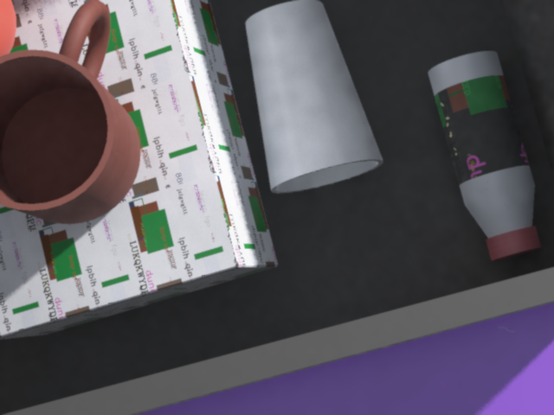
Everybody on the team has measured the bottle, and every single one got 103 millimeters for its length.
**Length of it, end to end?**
103 millimeters.

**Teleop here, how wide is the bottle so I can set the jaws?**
36 millimeters wide.

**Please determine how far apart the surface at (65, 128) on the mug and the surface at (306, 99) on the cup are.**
It comes to 114 millimeters.

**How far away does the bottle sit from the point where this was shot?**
That's 614 millimeters.

